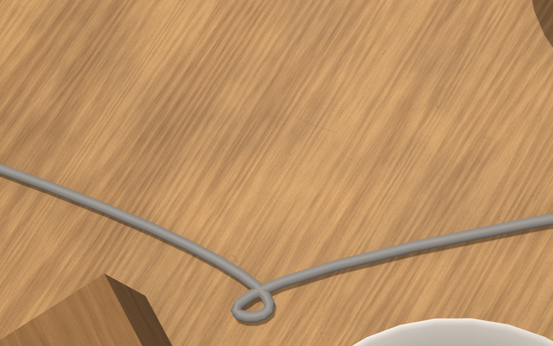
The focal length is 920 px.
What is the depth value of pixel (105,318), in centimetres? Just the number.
36.5

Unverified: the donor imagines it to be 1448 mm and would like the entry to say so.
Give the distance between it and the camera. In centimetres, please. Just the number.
36.5

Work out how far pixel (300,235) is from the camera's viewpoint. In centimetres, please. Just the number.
41.3

